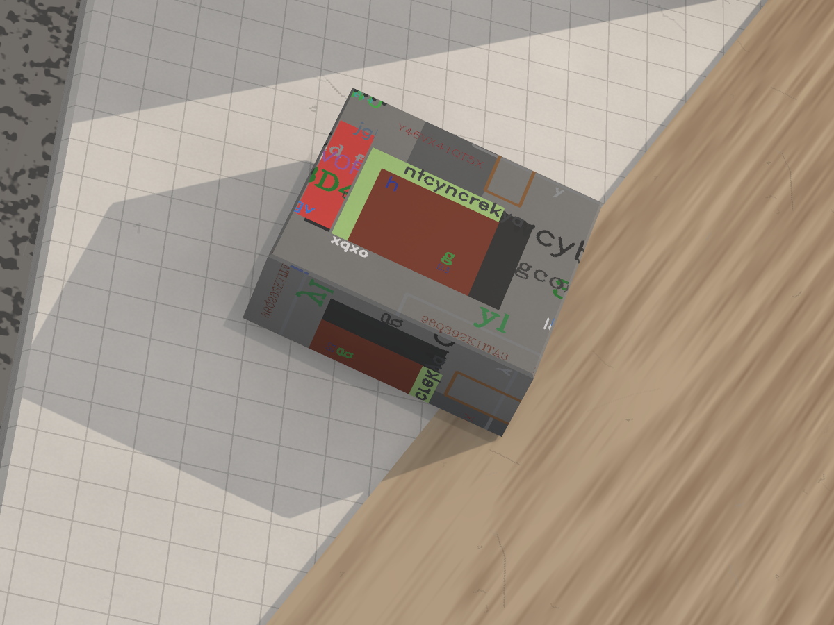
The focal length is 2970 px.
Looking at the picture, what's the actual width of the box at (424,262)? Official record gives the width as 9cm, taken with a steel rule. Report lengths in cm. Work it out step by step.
Physical size ~ 9.0 cm, as given
So the width is 9.0 cm.
